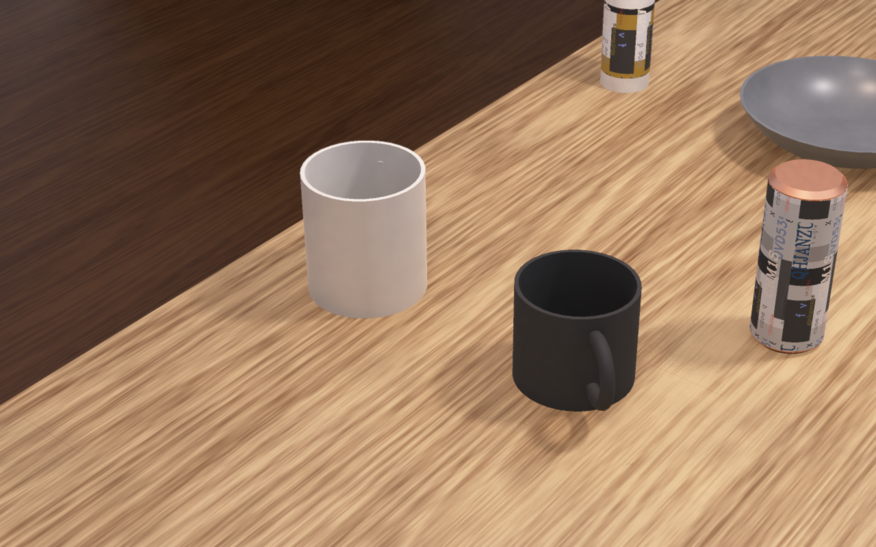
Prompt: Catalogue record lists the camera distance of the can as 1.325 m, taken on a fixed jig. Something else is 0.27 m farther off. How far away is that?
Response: 1.595 m

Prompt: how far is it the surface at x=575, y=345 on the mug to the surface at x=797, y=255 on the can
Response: 0.219 m

